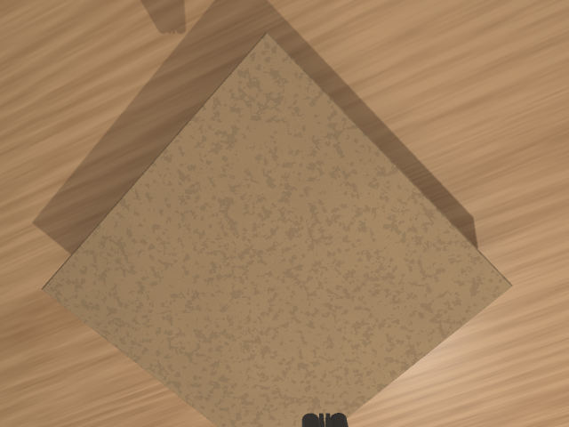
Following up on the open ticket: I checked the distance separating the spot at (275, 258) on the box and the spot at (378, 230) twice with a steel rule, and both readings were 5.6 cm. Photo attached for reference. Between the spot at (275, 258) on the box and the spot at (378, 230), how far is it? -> 5.6 cm.
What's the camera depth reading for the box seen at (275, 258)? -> Approximately 21.4 cm.
